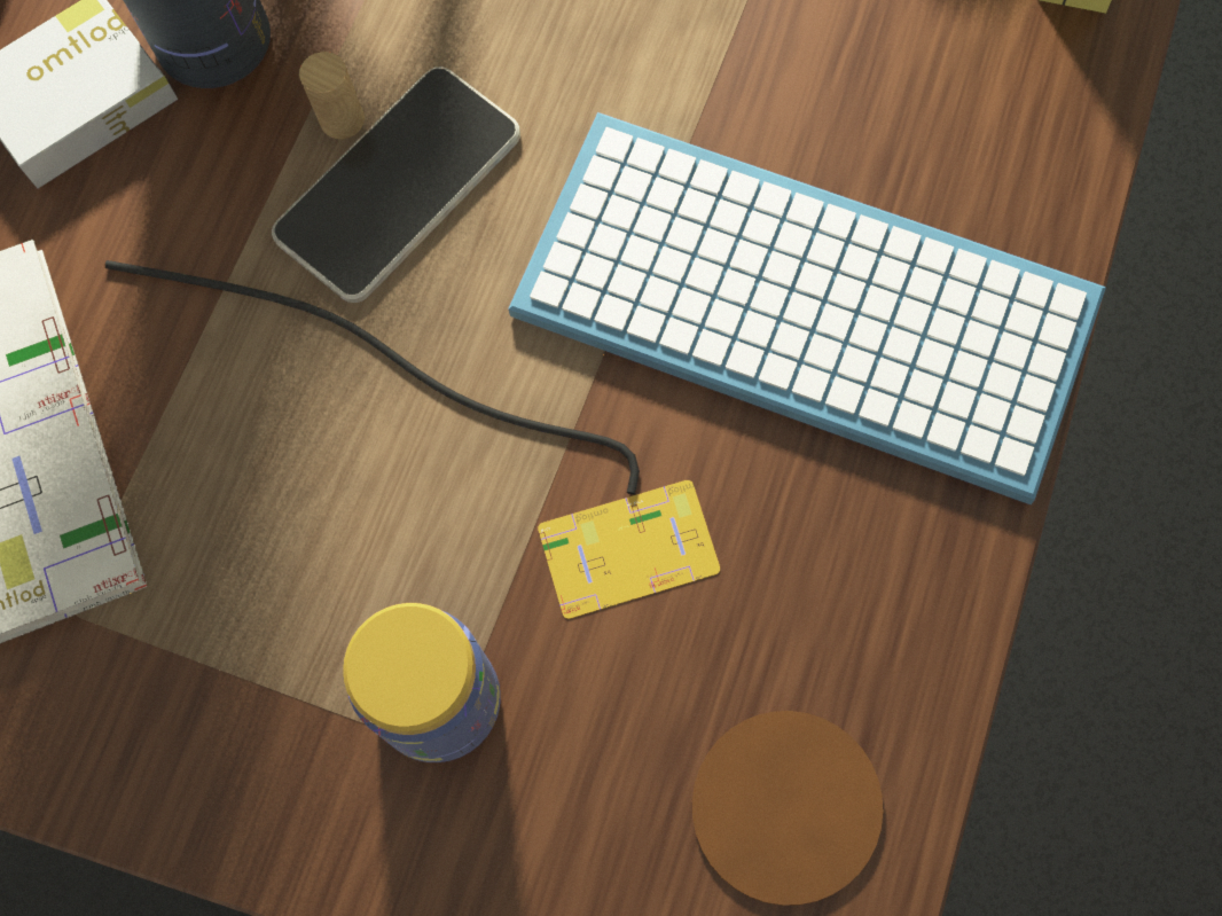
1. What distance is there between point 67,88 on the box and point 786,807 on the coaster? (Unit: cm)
Straight line: 56.2 centimeters.
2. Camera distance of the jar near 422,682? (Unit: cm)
Estimated at 74.3 centimeters.
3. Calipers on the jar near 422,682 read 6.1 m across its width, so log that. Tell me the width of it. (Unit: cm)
It looks closer to 6.1 centimeters, so I'd double-check that 6.1 m.
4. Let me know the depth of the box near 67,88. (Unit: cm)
Approximately 91.8 centimeters.
